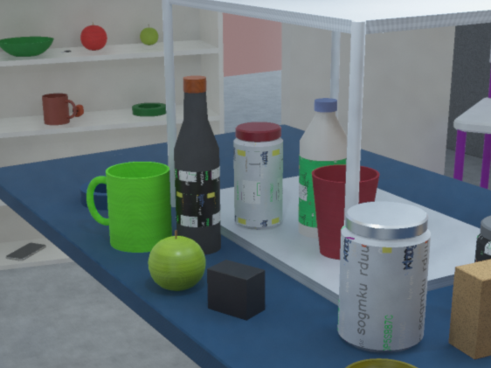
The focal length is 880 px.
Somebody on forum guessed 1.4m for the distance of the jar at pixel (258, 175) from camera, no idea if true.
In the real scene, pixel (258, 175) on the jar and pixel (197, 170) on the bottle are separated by 0.099m, point to point.
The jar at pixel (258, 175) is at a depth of 1.192m.
